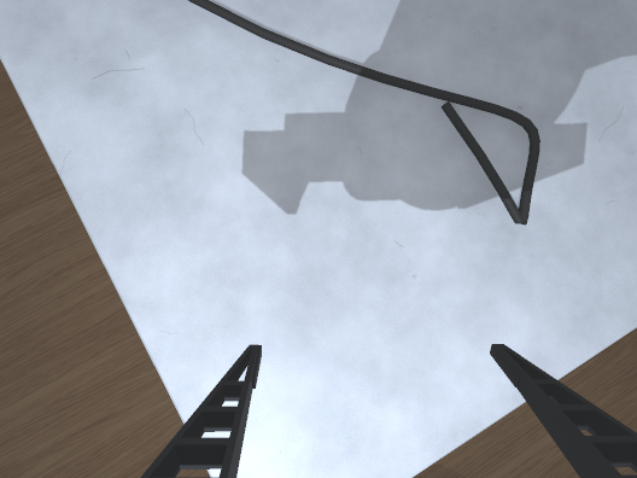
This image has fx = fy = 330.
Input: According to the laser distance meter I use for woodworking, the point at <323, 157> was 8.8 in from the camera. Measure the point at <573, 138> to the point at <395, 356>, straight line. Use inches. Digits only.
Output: 7.9
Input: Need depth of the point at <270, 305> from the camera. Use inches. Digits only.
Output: 8.3
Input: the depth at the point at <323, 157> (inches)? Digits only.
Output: 8.8
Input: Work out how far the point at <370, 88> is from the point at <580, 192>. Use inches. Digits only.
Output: 6.5
